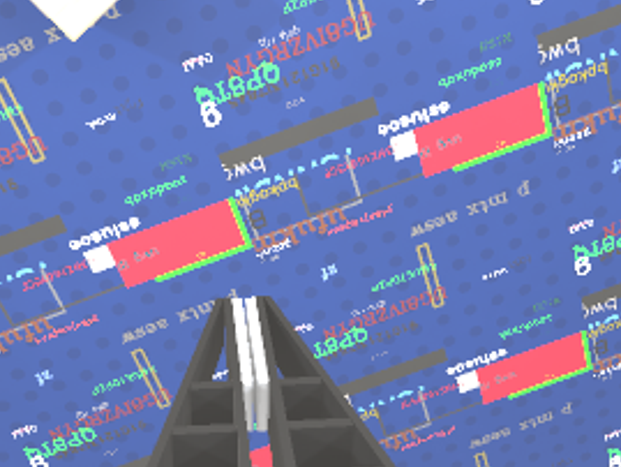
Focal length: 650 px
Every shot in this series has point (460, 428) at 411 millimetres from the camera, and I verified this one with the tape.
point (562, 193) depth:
344 millimetres
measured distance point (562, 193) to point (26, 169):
256 millimetres
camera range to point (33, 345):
317 millimetres
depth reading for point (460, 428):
411 millimetres
